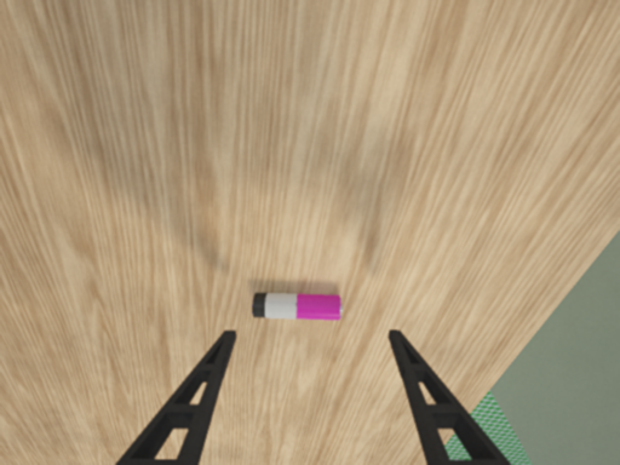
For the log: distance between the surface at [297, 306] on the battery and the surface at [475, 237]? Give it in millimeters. That's roughly 102 millimetres.
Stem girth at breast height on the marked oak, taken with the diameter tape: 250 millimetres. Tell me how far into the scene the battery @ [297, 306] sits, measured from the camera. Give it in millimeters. About 150 millimetres.
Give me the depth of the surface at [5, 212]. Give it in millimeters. That's 141 millimetres.
